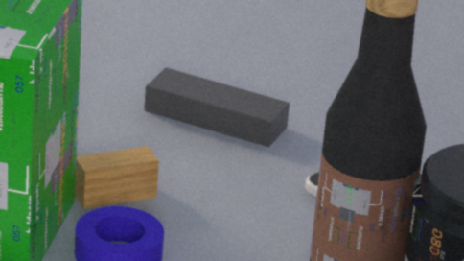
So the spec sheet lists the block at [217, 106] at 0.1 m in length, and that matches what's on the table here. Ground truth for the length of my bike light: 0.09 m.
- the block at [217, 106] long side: 0.1 m.
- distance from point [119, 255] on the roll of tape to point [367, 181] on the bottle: 0.17 m.
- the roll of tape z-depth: 1.24 m.
